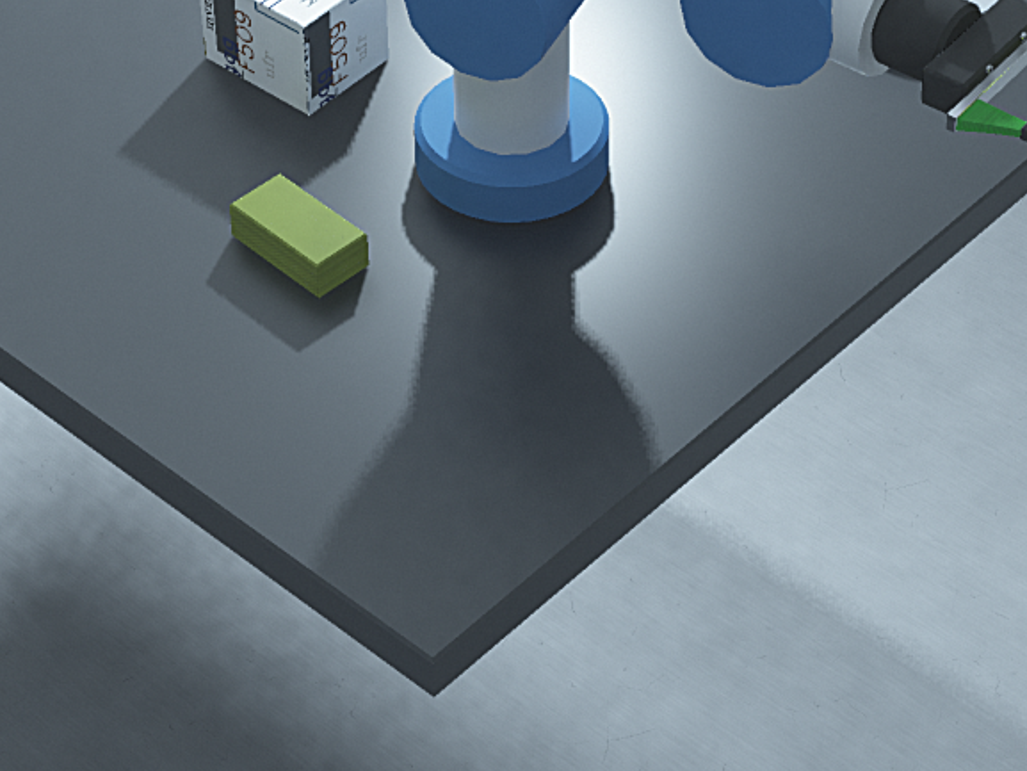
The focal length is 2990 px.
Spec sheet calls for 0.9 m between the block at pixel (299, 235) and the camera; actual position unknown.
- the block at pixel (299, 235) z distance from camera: 1.71 m.
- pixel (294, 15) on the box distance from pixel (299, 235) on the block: 0.16 m.
